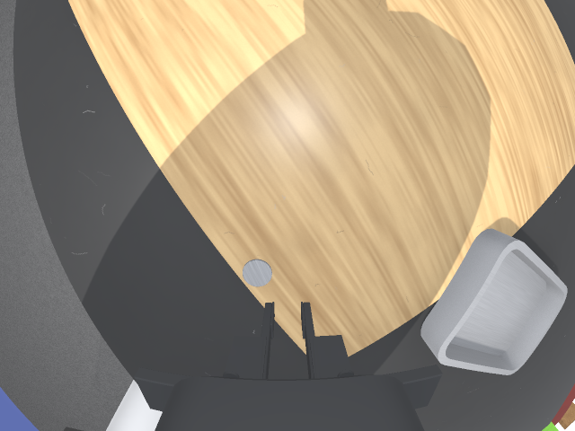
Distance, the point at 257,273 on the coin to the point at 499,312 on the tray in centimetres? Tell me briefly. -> Roughly 22.9 centimeters in a straight line.
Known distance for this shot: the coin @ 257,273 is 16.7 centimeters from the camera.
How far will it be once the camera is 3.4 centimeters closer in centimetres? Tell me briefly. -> Going by the figure you gave, it's 13.3 centimeters.
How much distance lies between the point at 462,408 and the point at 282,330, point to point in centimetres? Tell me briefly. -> 29.1 centimeters
